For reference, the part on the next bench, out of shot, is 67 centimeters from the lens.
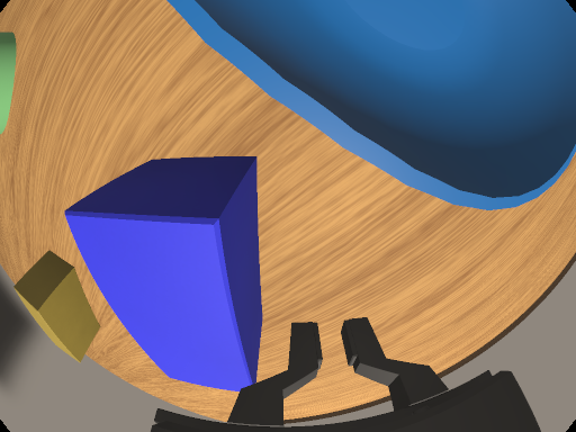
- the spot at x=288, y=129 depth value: 7.2 centimeters
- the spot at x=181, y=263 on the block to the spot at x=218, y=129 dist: 5.2 centimeters
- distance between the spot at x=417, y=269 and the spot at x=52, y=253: 26.7 centimeters
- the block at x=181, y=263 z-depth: 3.9 centimeters
